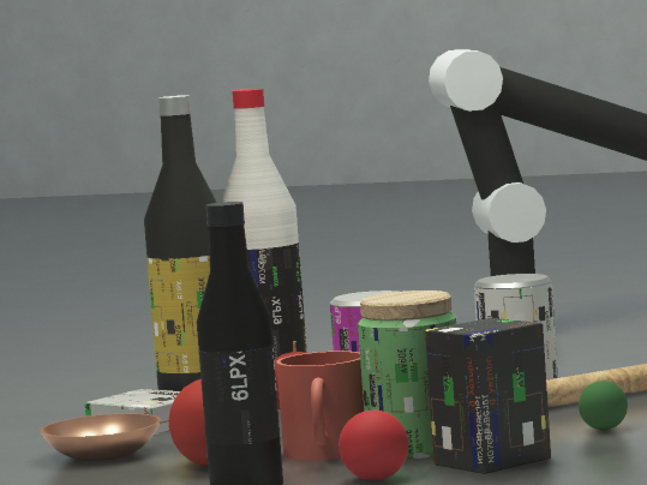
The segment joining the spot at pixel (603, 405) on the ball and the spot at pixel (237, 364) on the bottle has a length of 0.34 meters.
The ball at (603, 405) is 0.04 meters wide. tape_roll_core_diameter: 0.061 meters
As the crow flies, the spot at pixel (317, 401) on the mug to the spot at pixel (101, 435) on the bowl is 0.2 meters.
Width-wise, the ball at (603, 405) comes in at 0.04 meters.
